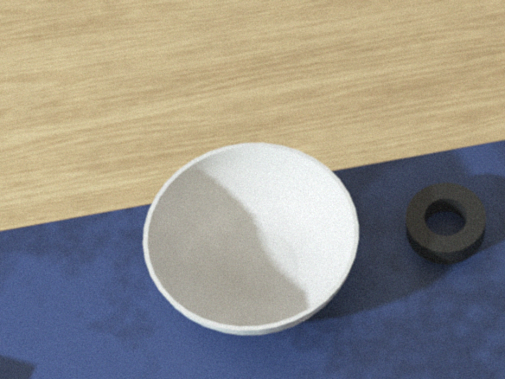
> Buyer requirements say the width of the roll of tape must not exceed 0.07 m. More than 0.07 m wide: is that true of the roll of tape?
Nope
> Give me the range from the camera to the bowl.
1.3 m
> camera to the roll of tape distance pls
1.3 m
